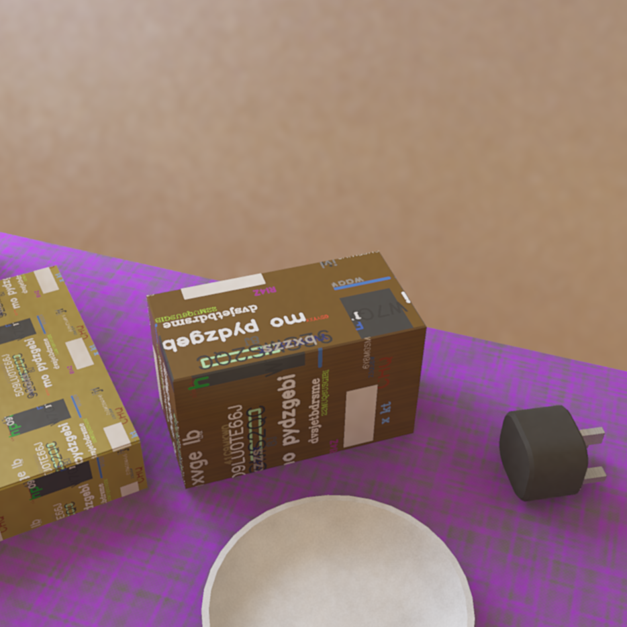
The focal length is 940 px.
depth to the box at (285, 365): 0.444 m
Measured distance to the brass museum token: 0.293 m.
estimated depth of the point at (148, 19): 0.745 m
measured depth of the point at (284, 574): 0.436 m
